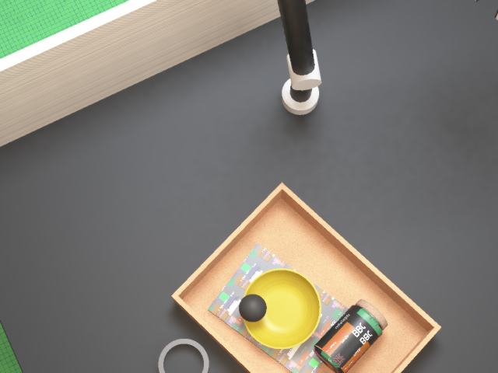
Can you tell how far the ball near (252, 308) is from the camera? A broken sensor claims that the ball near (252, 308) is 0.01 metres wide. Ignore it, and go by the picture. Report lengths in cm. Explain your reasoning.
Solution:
Actual span ≈ 5.0 cm
Edge pixels: (239, 308), (266, 308)
Span in the image = 266 - 239 = 27 px
Focal length ≈ 990 px
Distance = focal length · actual span / span in the image = 990 · 5.0 / 27 = 183.3 cm
